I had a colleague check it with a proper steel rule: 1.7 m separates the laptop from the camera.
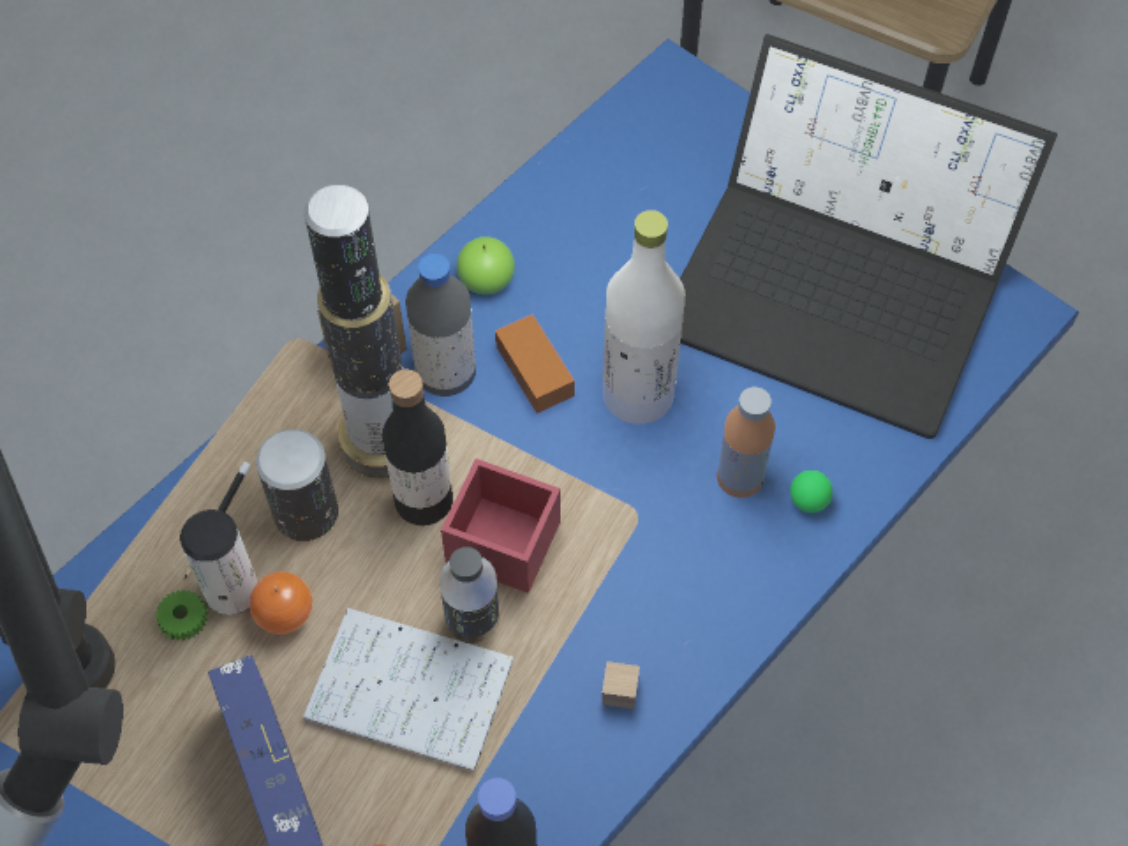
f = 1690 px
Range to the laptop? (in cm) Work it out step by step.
Distance: about 170.0 cm (as stated)
So the depth is 170.0 cm.
